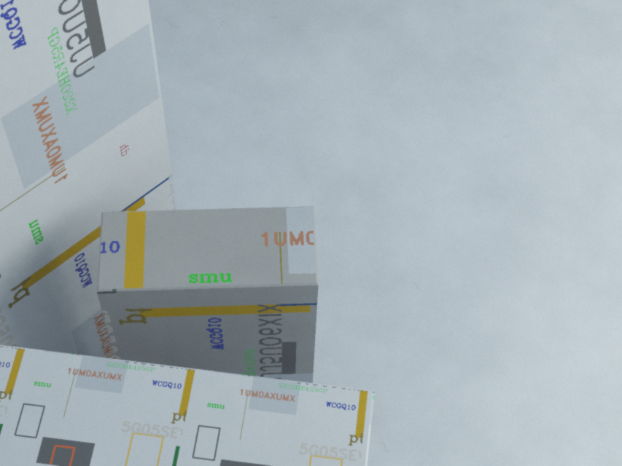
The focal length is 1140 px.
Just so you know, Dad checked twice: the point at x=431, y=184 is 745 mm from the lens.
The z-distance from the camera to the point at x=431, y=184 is 745 mm.
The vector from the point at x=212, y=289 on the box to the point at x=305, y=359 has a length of 83 mm.
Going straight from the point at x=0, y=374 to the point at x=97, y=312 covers 152 mm.
